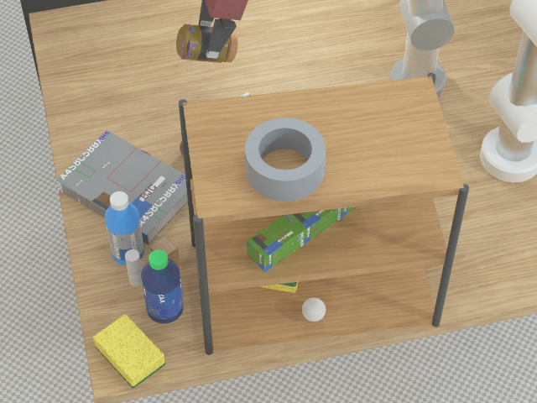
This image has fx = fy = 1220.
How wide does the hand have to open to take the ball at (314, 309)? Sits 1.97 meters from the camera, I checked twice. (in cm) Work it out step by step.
Depth = 197.0 cm, as given
Endpoints: (302, 309), (325, 309)
Apparent size = 325 - 302 = 23 px
Real size = depth × apparent size / focal length = 197.0 × 23 / 1220 = 3.7 cm
